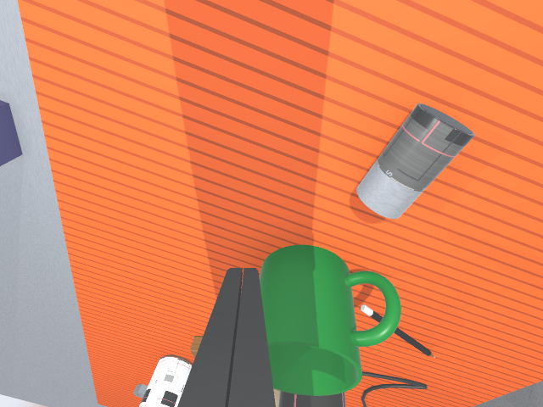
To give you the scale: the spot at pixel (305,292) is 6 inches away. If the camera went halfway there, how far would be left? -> 3 inches
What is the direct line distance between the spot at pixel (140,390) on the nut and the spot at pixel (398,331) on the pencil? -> approx. 14.1 inches
